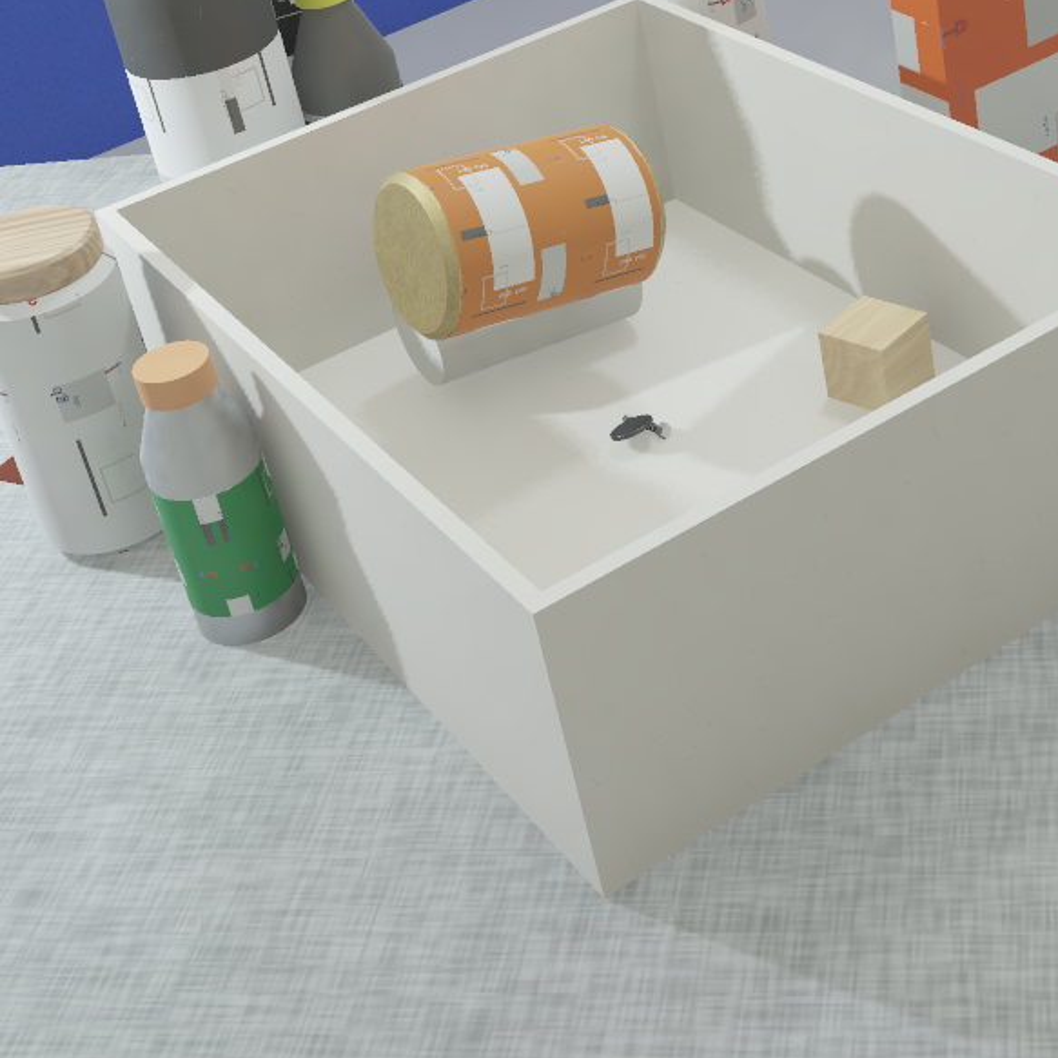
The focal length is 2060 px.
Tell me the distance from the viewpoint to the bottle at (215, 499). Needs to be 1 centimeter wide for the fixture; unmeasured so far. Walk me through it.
Physical size ≈ 4.4 cm
Endpoints: (159, 510), (269, 473)
Size in the image = √((269 − 159)² + (510 − 473)²) = 116 px
Depth = focal length × physical size / size in the image = 2060 × 4.4 / 116 = 78.1 cm
